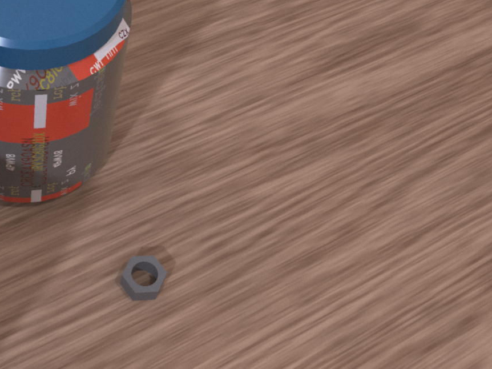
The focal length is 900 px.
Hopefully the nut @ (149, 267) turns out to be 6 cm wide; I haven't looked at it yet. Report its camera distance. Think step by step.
Actual span ≈ 1.6 cm
Edge pixels: (125, 268), (161, 287)
Span in pixels = √((161 − 125)² + (287 − 268)²) = 41 px
Distance = focal length × actual span ÷ span in pixels = 900 × 1.6 ÷ 41 = 35.1 cm
